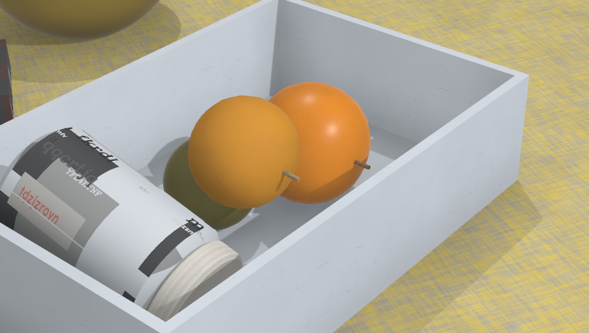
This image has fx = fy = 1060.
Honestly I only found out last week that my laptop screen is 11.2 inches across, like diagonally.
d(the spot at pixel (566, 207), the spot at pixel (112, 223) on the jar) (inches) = 11.4
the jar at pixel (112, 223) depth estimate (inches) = 20.1
